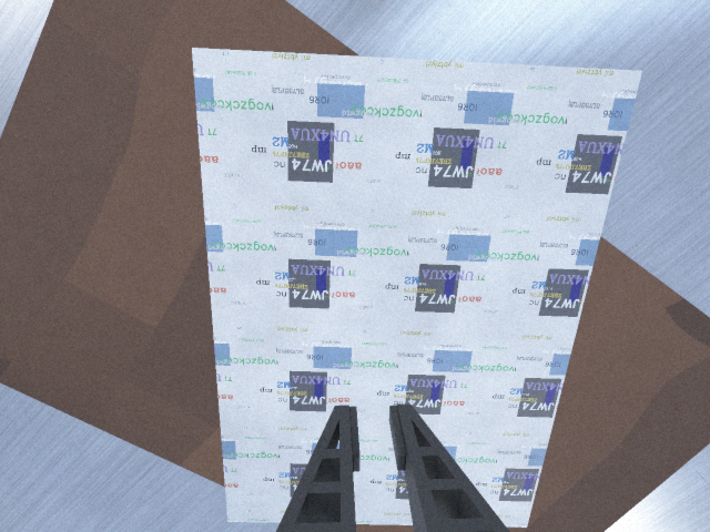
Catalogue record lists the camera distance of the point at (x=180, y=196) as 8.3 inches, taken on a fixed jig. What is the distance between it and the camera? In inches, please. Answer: 8.3 inches.
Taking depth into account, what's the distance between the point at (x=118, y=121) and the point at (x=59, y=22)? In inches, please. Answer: 1.7 inches.
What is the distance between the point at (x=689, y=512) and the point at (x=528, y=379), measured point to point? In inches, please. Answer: 6.3 inches.
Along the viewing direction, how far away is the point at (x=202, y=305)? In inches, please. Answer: 9.1 inches.
